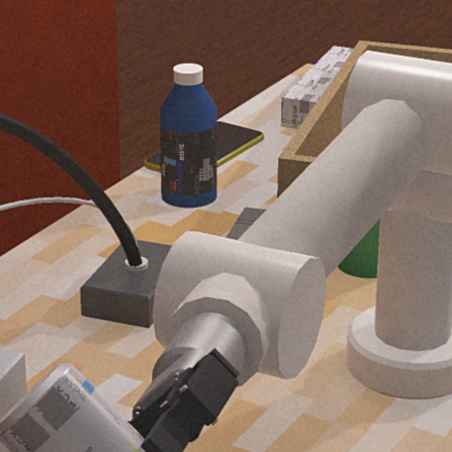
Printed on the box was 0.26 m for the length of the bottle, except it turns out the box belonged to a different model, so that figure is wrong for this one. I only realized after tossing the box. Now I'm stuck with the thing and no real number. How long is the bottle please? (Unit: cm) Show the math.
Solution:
Depth ≈ 150.3 cm
Edges: (188, 64), (188, 207)
Size in pixels = 207 - 64 = 143 px
Focal length ≈ 1450 px
Actual size = depth · size in pixels / focal length = 150.3 · 143 / 1450 = 14.8 cm
